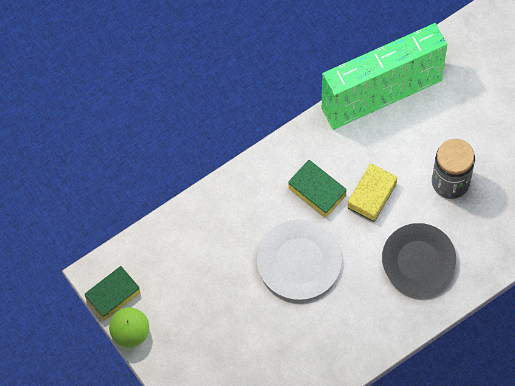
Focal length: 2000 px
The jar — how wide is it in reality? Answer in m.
About 0.08 meters
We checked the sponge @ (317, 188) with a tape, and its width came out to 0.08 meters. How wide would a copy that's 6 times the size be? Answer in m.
0.48 meters
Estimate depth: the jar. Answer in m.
About 4.31 meters
